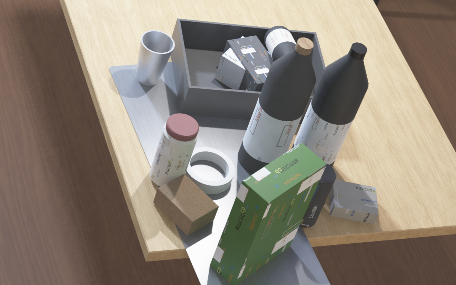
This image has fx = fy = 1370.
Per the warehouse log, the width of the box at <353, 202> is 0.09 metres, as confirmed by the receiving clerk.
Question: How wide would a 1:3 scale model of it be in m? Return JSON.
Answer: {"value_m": 0.03}

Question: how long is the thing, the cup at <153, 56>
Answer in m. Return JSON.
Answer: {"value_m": 0.11}

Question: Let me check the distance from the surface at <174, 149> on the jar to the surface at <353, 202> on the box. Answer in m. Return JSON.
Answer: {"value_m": 0.37}

